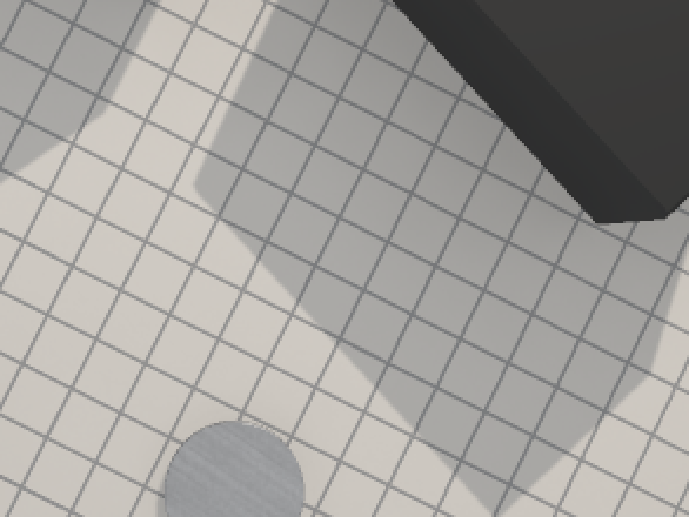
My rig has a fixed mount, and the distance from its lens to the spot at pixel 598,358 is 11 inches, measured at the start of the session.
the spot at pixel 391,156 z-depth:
10.8 inches.
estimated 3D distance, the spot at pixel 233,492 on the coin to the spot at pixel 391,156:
3.2 inches.
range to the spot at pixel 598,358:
11 inches.
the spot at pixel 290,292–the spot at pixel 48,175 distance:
2.3 inches.
